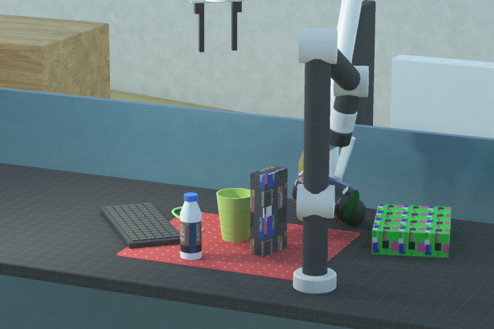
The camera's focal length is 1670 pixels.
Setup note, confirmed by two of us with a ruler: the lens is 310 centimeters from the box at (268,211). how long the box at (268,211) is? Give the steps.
Depth = 310.0 cm (from the question)
Endpoints: (268, 167), (268, 254)
Size in pixels = 254 - 167 = 87 px
Physical size = depth * size in pixels / focal length = 310.0 * 87 / 1670 = 16.1 cm
